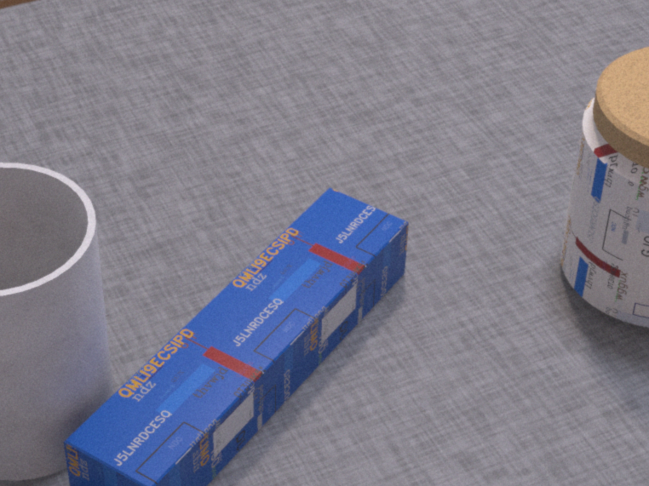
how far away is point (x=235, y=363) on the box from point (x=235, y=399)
~2 cm
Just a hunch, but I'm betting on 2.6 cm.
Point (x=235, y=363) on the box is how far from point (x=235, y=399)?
~2 cm
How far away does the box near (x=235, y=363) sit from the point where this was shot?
~64.7 cm
